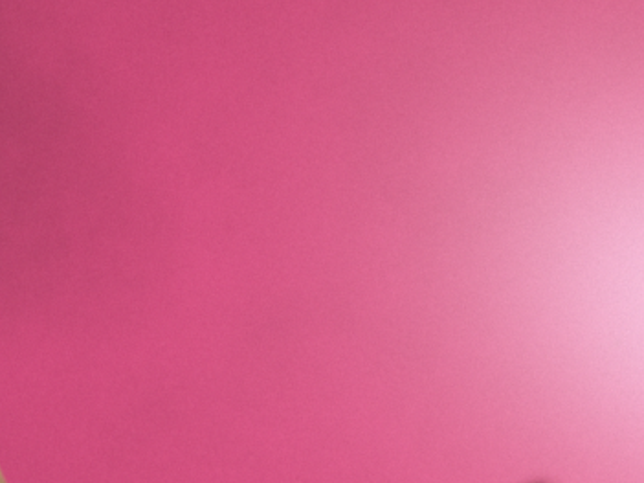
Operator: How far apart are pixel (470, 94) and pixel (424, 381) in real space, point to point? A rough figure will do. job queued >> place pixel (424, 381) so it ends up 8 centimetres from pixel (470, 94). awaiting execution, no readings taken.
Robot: Roughly 7 centimetres
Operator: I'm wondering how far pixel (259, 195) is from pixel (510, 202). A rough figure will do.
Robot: Roughly 6 centimetres
